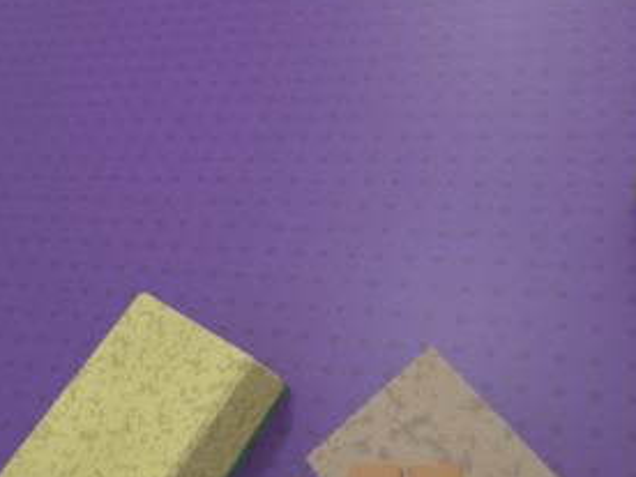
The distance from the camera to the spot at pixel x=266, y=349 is 0.25 m.
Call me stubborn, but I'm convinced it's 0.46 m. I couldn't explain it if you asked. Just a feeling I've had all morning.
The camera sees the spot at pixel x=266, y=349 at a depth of 0.25 m.
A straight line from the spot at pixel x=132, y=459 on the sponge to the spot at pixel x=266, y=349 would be 0.07 m long.
